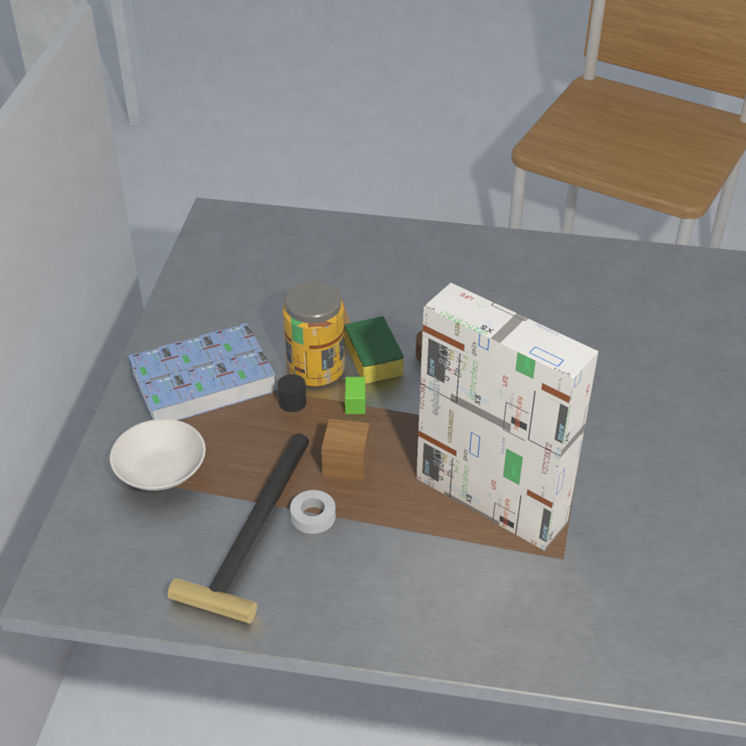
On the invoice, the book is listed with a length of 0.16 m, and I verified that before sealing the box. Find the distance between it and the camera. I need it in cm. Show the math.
True span = 16.0 cm (as stated)
Edges: (139, 391), (264, 356)
Apparent span = sqrt((264 - 139)^2 + (391 - 356)^2) = 130 px
Focal length: about 1180 px
Depth = focal length * true span / apparent span = 1180 * 16.0 / 130 = 145.2 cm
